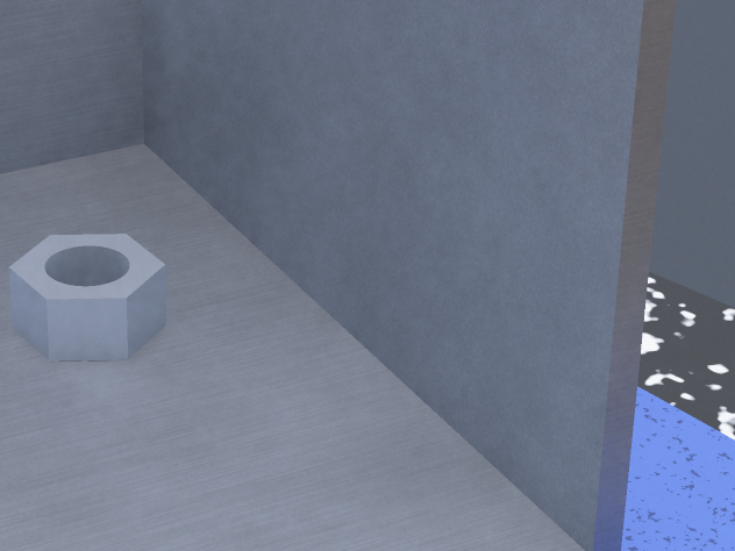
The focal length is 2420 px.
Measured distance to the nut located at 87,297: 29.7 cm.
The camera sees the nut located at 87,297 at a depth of 29.7 cm.
